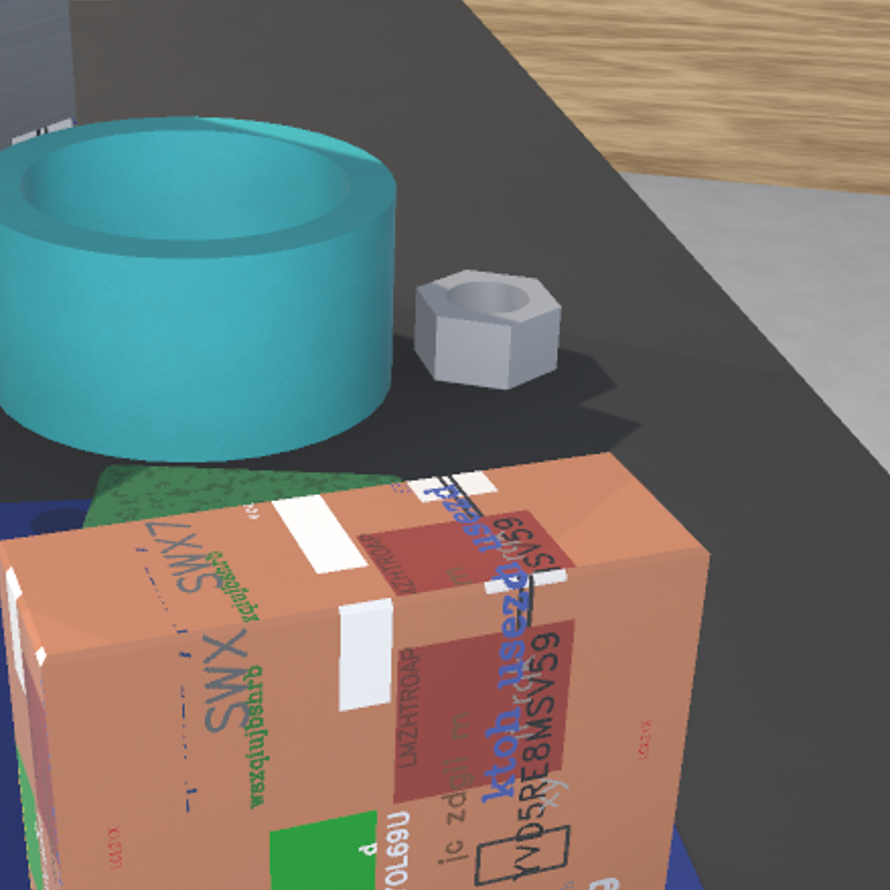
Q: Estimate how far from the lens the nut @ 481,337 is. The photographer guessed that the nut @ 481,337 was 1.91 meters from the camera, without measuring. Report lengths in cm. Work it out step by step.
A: Real size ≈ 3.6 cm
Endpoints: (415, 324), (559, 335)
Size in pixels = √((559 − 415)² + (335 − 324)²) = 144 px
Focal length ≈ 1870 px
Distance = focal length × real size / size in pixels = 1870 × 3.6 / 144 = 46.8 cm
